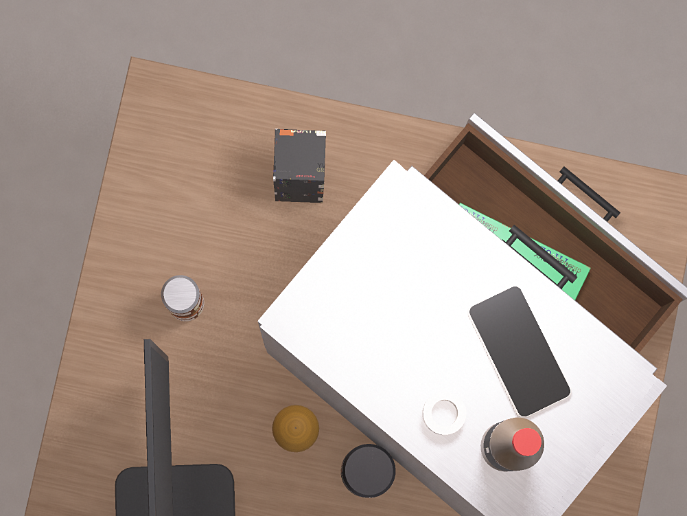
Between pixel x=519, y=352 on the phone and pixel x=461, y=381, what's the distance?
Approximately 8 centimeters.

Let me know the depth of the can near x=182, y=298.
Close to 263 centimeters.

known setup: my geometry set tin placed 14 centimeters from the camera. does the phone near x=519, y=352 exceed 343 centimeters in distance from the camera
Nope

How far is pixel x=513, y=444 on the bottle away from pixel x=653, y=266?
Around 63 centimeters.

